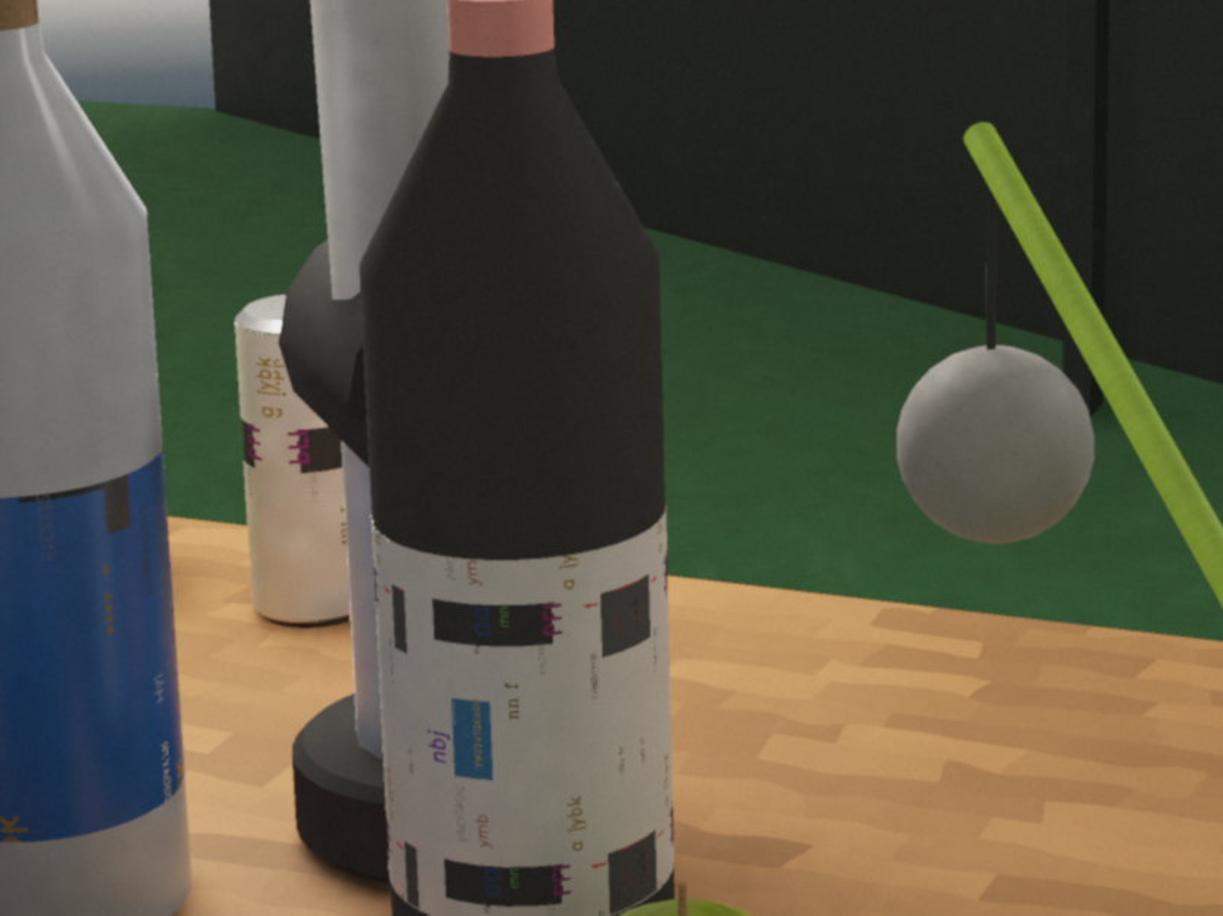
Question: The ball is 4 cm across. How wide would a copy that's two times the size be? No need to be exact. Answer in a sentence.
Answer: Going by the figure you gave, it's 8 cm.

